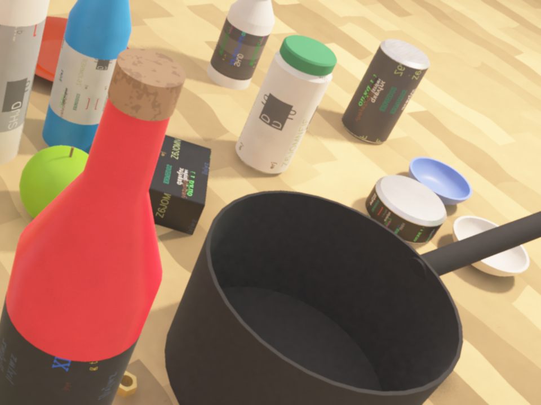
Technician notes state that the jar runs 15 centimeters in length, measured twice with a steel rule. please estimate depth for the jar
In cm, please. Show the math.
Physical size ≈ 15.0 cm (given)
Edge pixels: (253, 169), (315, 40)
Size in the image = √((315 - 253)² + (169 - 40)²) = 143 px
Focal length ≈ 740 px
Depth = focal length · physical size / size in the image = 740 · 15.0 / 143 = 77.6 cm
